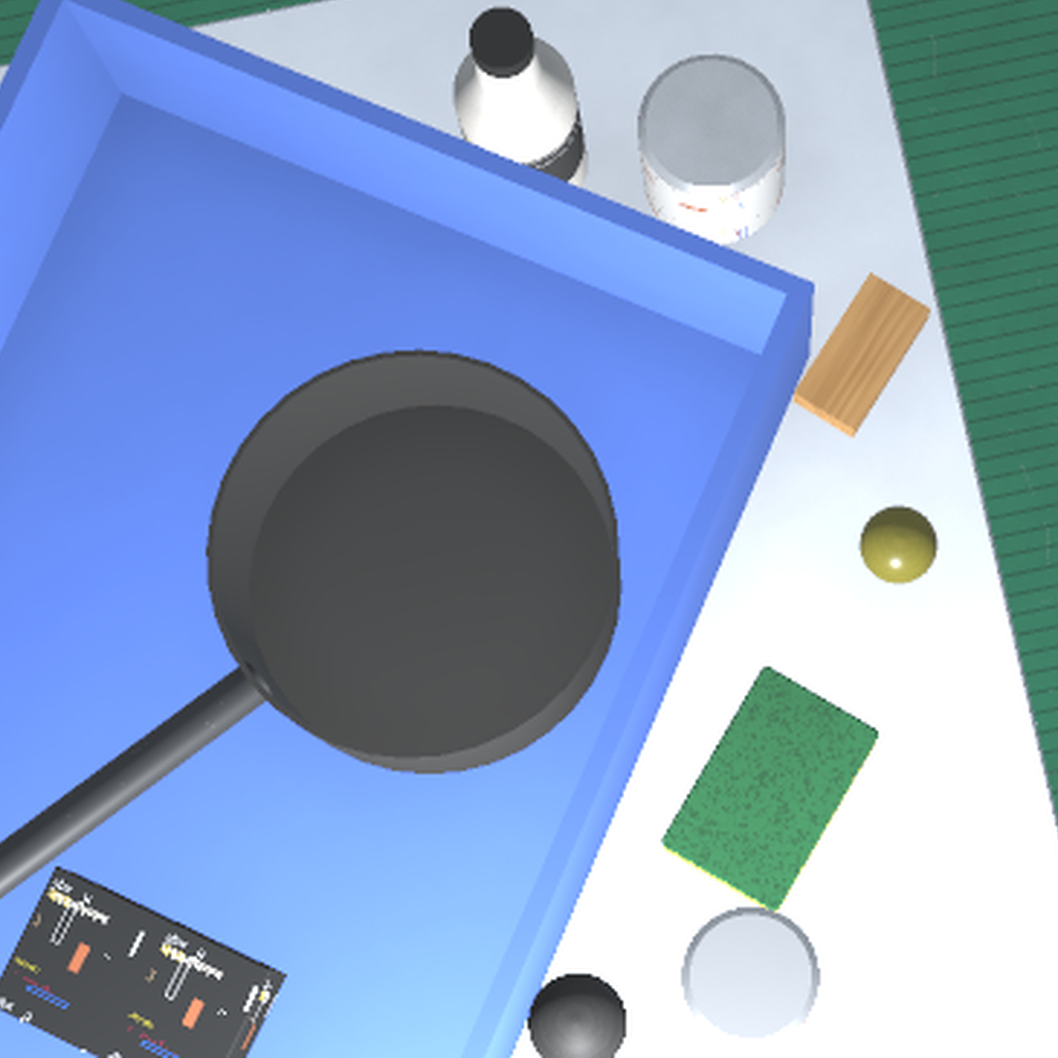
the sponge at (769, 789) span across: 7 cm.
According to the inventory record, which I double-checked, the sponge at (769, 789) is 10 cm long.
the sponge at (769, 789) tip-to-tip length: 10 cm.
